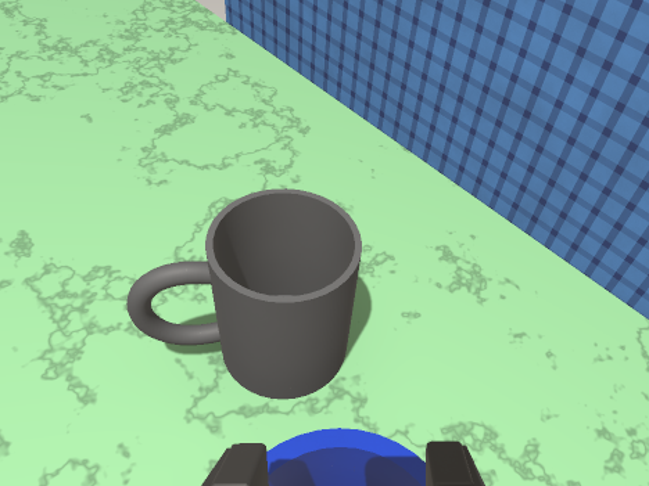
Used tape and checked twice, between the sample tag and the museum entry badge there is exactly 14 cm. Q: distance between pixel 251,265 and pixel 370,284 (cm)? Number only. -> 7.7
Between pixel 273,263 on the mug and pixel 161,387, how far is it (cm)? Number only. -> 8.2
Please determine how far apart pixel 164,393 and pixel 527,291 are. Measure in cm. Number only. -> 21.3
